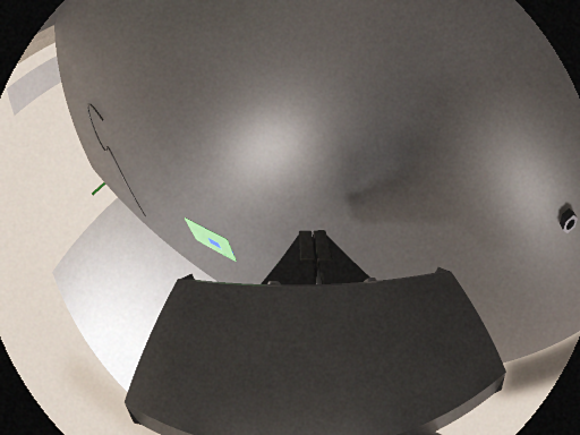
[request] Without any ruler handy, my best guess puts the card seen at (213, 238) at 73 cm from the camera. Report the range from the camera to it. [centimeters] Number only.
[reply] 25
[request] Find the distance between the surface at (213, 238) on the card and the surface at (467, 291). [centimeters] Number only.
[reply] 29.2
